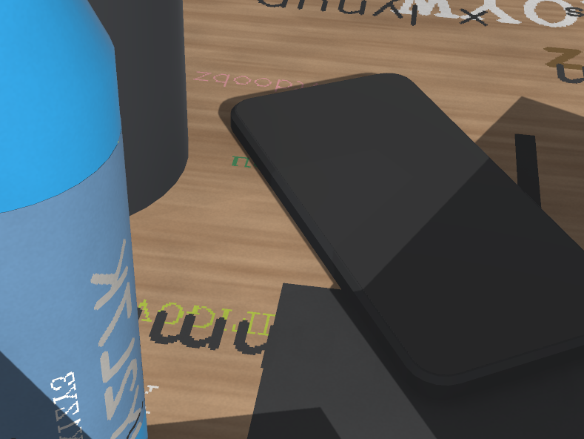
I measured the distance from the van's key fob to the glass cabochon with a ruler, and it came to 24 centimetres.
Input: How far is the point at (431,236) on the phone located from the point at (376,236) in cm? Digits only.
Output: 1.6
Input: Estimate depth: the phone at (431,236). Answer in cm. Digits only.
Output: 30.2
